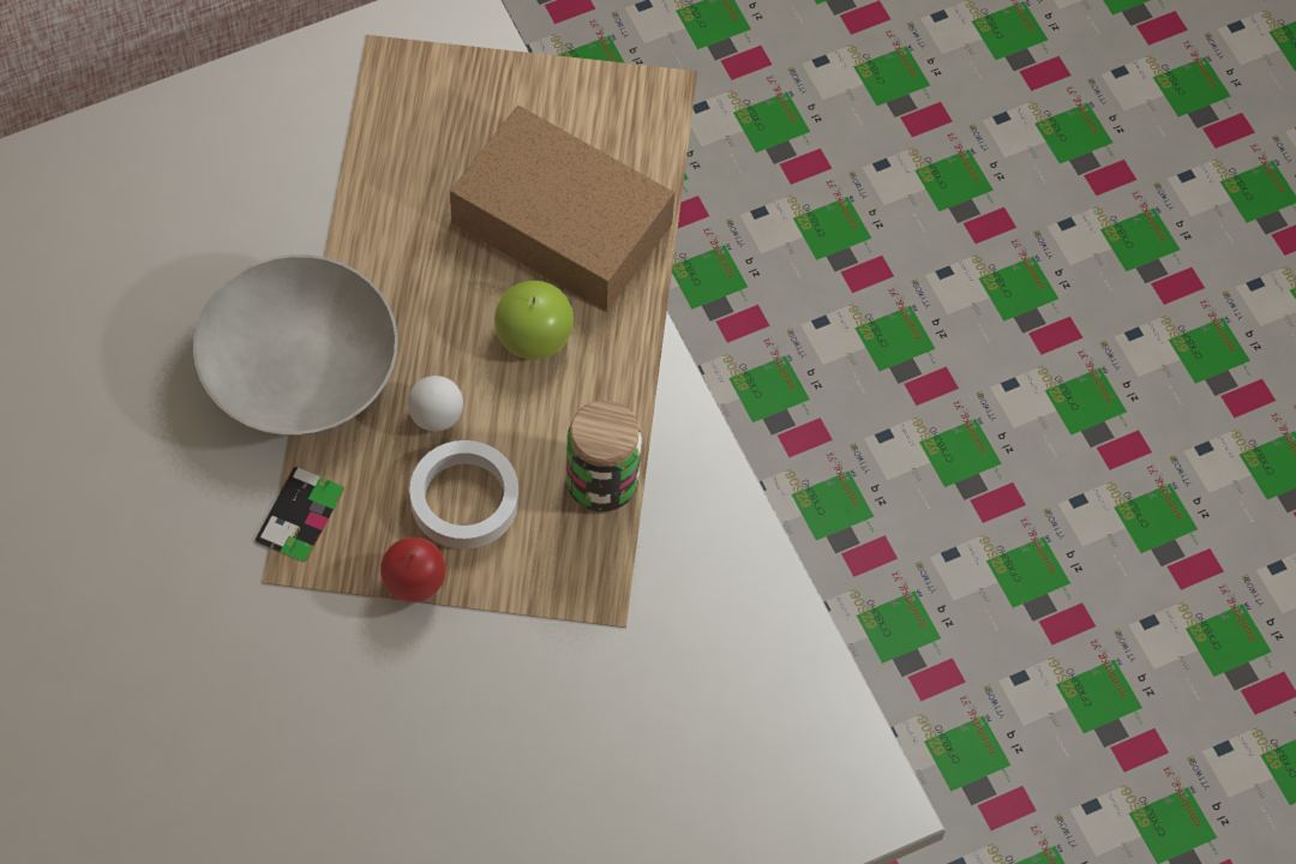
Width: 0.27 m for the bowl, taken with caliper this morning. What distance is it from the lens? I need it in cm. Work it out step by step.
Actual size: about 27.0 cm (given)
Endpoints: (193, 345), (396, 345)
Size in the image = 396 - 193 = 203 px
Focal length: about 2960 px
Depth = focal length * actual size / size in the image = 2960 * 27.0 / 203 = 393.7 cm
